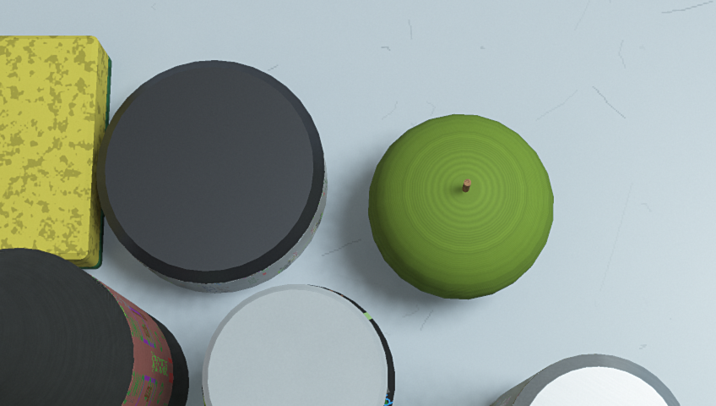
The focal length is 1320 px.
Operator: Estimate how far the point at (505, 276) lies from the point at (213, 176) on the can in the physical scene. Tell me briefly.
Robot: From the point at (213, 176) on the can to the point at (505, 276) it is 11.3 centimetres.
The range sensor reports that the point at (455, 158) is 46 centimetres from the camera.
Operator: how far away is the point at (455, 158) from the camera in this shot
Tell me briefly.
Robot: Along the camera's viewing axis, the point at (455, 158) is 46 centimetres out.
